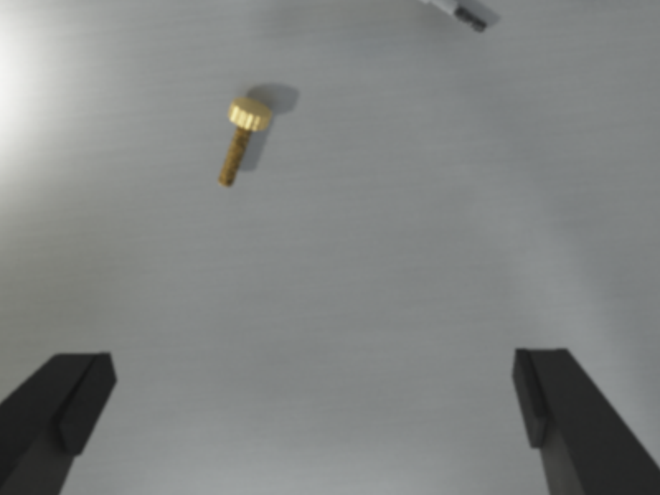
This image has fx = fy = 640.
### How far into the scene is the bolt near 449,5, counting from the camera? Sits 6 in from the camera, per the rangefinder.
The answer is 6 in.

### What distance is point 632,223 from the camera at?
That's 7.4 in.

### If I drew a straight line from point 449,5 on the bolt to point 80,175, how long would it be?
It comes to 4.5 in.

